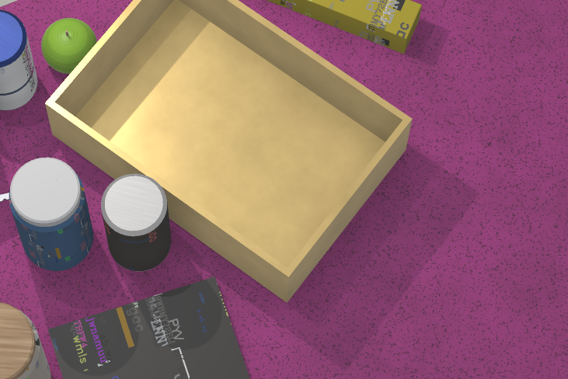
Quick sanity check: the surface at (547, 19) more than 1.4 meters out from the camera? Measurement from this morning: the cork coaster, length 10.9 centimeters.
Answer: yes
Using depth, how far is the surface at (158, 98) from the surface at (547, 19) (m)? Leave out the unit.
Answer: 0.44
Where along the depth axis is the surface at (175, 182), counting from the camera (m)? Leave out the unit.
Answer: 2.12
